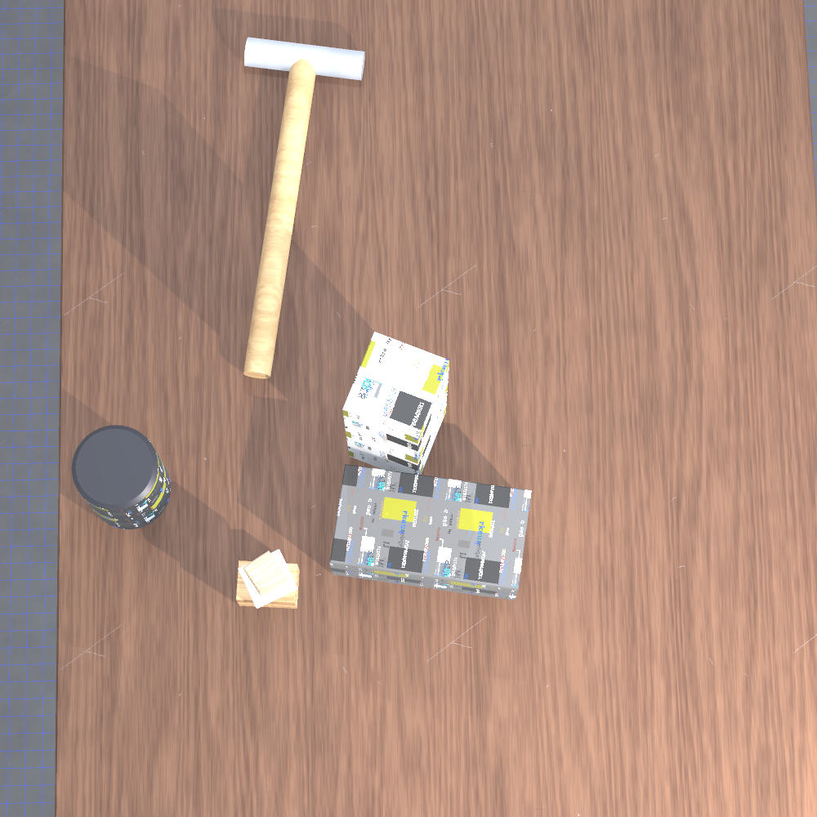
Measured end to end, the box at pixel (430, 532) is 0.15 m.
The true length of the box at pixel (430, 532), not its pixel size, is 0.15 m.
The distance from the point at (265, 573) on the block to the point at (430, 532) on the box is 0.14 m.
